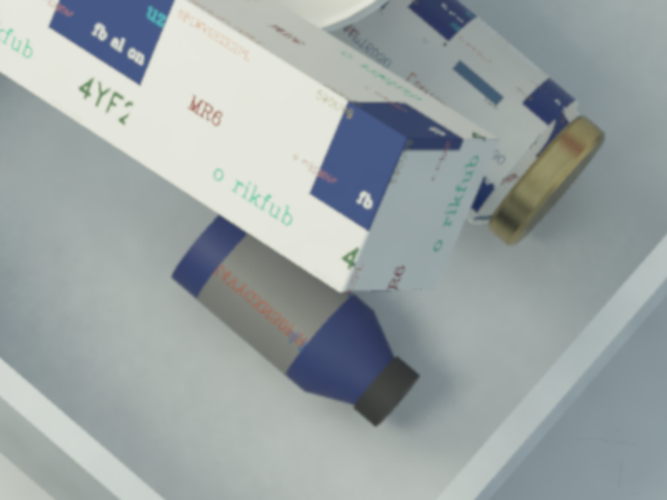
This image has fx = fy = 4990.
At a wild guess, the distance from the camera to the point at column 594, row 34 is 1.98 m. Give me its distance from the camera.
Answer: approximately 2.23 m
